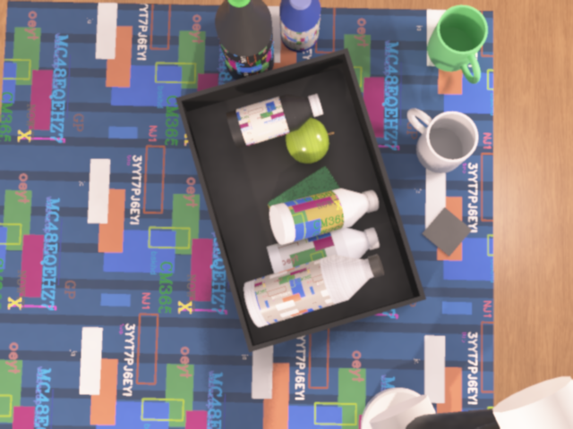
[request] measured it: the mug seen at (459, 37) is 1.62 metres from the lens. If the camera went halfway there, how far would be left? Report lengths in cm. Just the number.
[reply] 81
